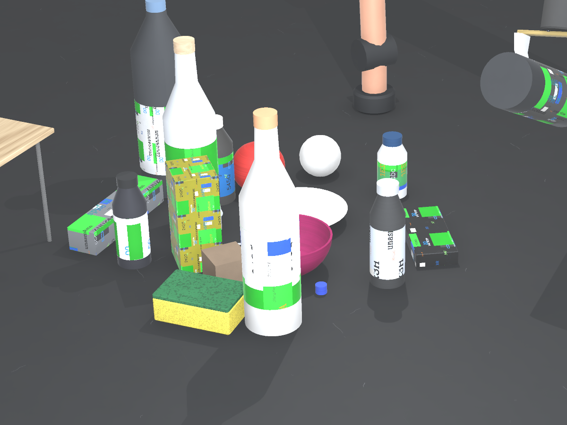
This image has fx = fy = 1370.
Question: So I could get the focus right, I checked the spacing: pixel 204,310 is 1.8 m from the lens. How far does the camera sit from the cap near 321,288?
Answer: 1.88 m.

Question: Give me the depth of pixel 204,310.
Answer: 1.8 m.

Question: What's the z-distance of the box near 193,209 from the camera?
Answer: 1.91 m.

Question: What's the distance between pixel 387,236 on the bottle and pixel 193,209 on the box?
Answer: 0.27 m.

